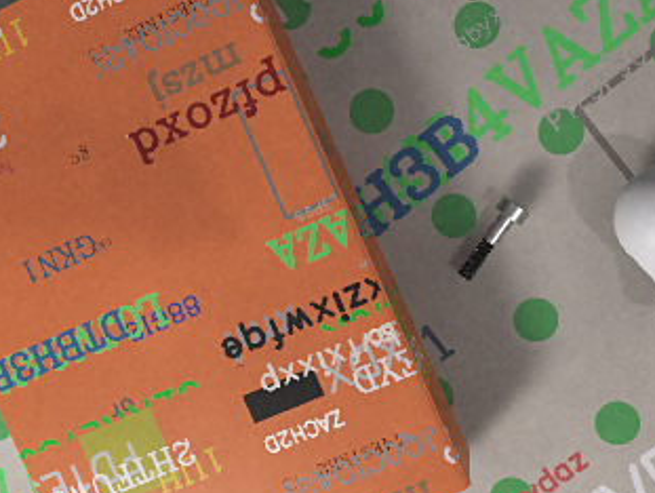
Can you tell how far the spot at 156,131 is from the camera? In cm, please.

23 cm

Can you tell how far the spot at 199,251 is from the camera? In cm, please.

23 cm

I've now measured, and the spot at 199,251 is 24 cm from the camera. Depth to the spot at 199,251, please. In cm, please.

24 cm

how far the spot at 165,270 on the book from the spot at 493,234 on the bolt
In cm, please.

12 cm

